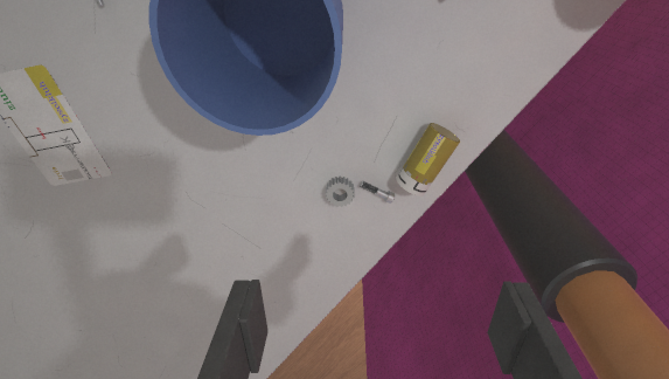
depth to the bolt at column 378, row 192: 305 mm.
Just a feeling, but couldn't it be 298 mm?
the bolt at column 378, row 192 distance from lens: 305 mm.
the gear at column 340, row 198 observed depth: 311 mm.
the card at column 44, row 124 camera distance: 293 mm.
